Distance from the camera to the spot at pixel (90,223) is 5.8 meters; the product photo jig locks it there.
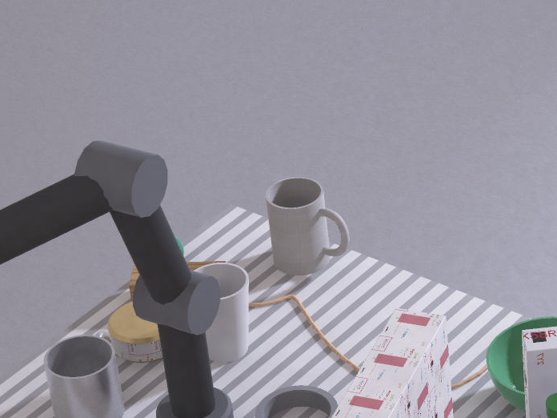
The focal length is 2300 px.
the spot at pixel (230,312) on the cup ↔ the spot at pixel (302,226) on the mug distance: 0.25 meters
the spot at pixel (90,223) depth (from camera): 5.8 meters
